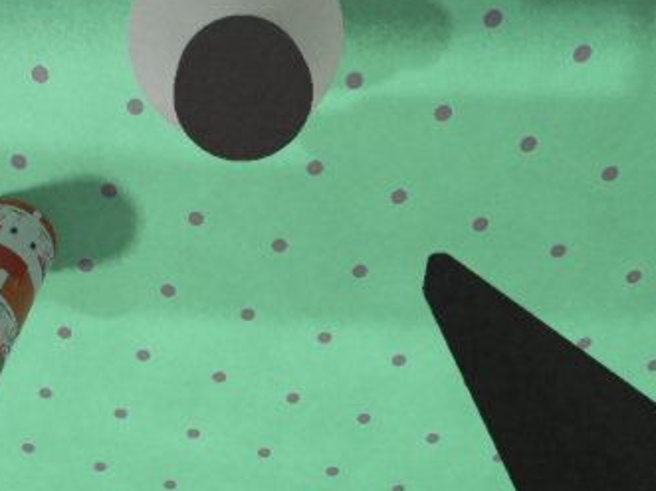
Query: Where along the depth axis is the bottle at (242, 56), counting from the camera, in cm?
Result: 13.1cm
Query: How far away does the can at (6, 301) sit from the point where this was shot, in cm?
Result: 26.7cm
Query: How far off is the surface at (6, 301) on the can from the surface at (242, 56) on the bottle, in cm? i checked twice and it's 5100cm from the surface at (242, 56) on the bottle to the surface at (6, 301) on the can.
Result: I think there's been a mix-up: it looks like 19.6cm, not 5100cm.
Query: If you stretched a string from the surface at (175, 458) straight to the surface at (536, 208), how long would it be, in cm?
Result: 28cm
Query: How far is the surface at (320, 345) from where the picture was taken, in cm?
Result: 41cm
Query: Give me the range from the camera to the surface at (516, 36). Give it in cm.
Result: 33.6cm
